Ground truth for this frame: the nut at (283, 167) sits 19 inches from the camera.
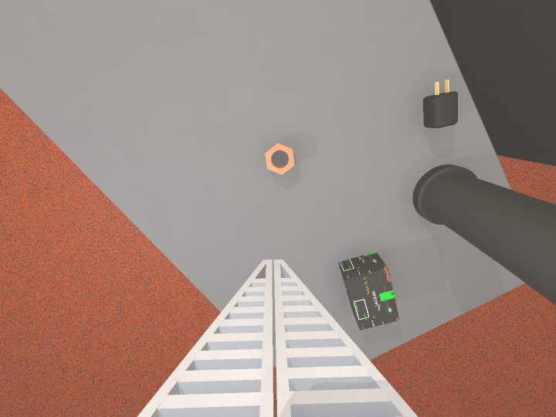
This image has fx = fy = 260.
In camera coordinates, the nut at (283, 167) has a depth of 19 inches.
